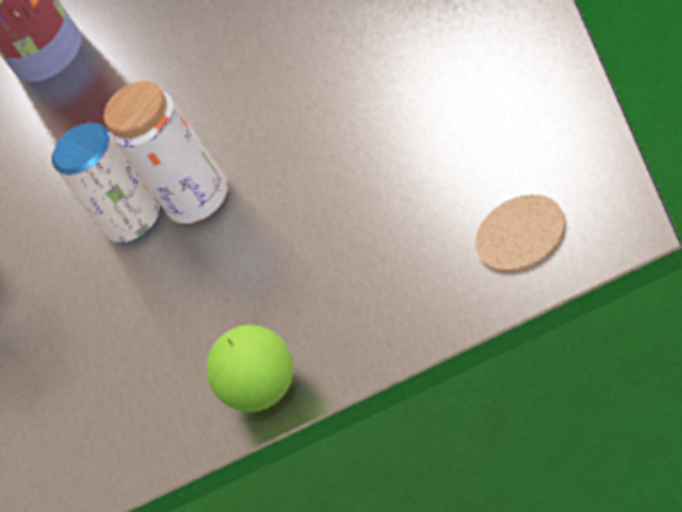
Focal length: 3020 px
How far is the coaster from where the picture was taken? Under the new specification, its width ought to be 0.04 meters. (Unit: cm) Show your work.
Actual size ≈ 8.7 cm
Endpoints: (479, 253), (562, 211)
Size in pixels = sqrt((562 - 479)^2 + (253 - 211)^2) = 93 px
Distance from the camera = focal length * actual size / size in pixels = 3020 * 8.7 / 93 = 282.5 cm
